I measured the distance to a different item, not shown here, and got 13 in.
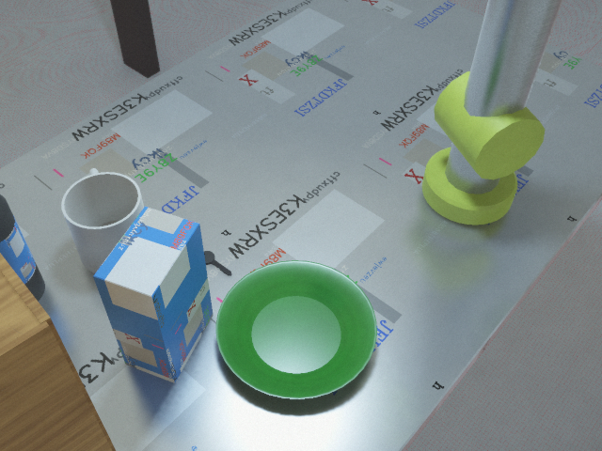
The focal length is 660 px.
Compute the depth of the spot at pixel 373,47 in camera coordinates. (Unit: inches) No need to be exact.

43

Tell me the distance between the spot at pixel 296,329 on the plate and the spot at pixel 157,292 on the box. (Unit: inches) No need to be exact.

8

